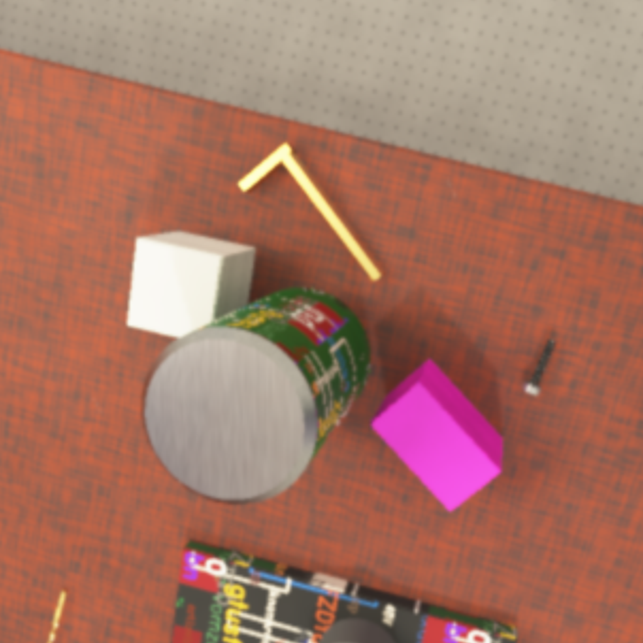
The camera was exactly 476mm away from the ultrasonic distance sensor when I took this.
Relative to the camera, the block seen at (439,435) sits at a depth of 322mm.
